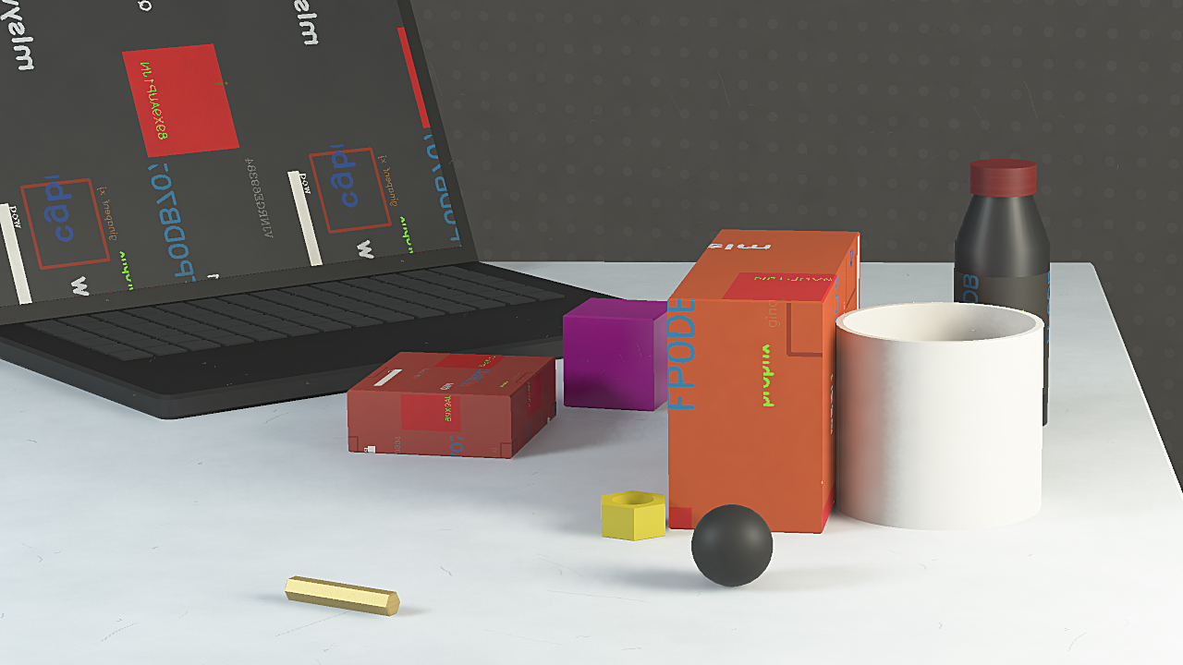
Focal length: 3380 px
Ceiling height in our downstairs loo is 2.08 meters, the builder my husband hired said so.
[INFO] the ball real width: 0.03 meters
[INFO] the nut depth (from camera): 1.36 meters
